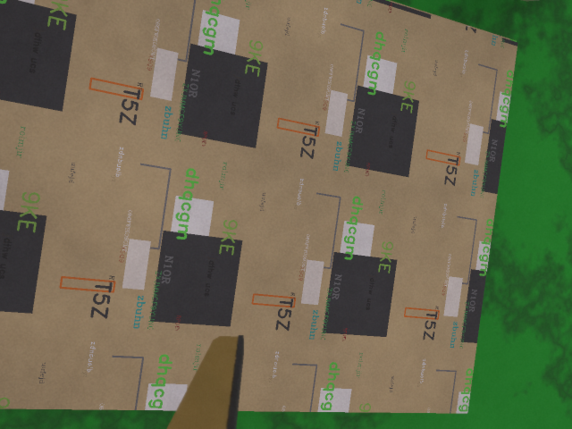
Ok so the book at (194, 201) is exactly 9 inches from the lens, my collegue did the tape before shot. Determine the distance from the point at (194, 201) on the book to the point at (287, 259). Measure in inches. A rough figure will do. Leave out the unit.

2

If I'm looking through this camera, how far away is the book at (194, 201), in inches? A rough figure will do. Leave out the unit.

9

